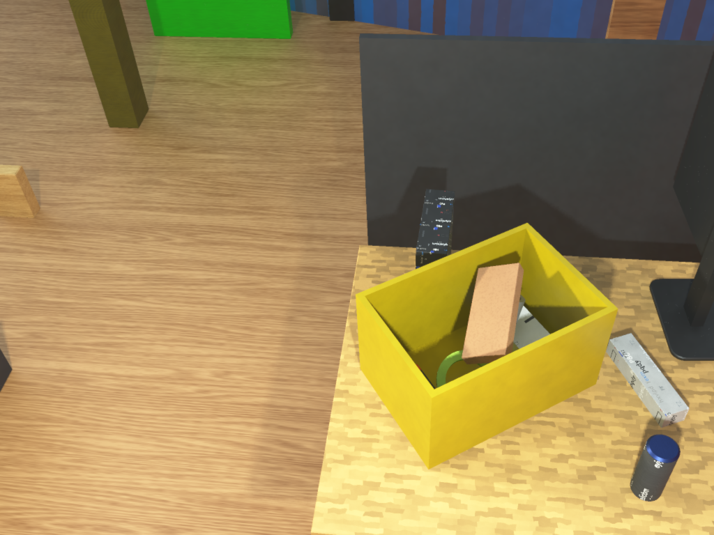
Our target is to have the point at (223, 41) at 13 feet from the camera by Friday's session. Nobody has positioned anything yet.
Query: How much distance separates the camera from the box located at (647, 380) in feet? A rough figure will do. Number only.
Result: 5
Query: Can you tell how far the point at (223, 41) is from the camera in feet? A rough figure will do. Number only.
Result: 14
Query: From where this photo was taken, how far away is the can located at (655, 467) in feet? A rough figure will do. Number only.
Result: 4
